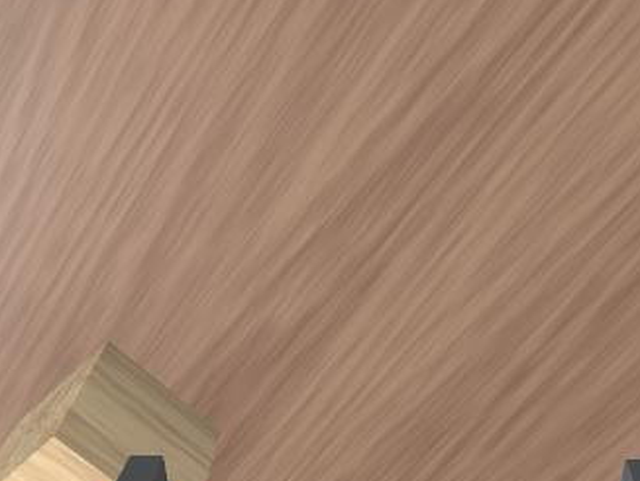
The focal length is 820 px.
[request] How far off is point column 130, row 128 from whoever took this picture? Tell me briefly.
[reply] Estimated at 200 mm.
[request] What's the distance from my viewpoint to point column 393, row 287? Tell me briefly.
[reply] About 212 mm.
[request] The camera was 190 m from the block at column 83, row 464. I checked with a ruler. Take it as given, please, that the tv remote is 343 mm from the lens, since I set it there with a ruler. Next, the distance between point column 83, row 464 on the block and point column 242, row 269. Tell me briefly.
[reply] 61 mm or so.
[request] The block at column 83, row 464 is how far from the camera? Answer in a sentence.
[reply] That 190 m doesn't fit this picture. I'd estimate 191 mm.
